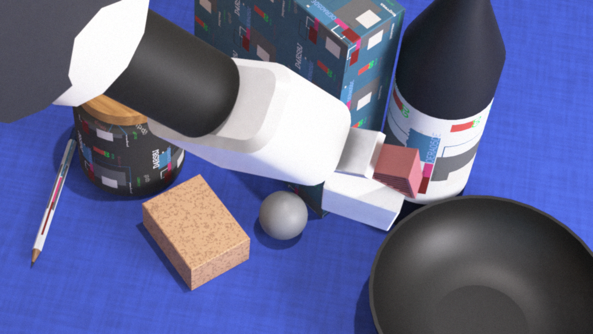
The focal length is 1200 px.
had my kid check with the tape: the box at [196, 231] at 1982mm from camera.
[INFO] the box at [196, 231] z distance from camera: 1982mm
